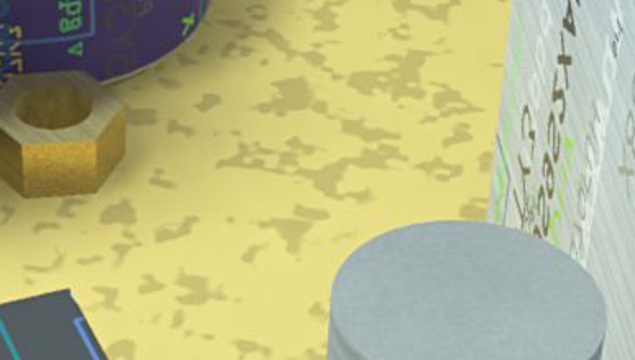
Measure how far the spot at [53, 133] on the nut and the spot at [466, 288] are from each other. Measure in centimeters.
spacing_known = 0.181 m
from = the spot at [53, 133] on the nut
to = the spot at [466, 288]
18.1 centimeters

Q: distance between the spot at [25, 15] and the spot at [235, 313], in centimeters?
7.1 centimeters

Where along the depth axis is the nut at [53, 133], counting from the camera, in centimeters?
37.7 centimeters

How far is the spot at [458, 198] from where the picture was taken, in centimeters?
38.7 centimeters

